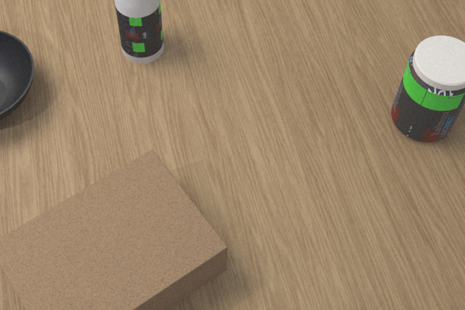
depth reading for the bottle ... 1.009 metres
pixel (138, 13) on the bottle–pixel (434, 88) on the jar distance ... 0.41 metres
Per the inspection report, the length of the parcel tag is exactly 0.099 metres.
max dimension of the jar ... 0.154 metres
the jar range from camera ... 0.929 metres
